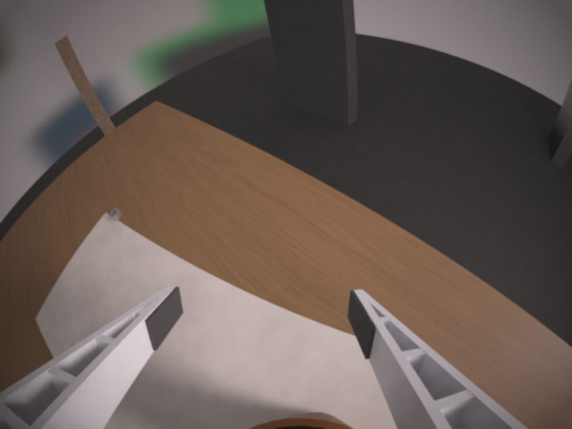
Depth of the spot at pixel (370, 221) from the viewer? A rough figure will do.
about 23 centimetres
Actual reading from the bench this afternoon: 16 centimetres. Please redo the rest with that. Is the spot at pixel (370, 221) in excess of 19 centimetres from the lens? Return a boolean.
false
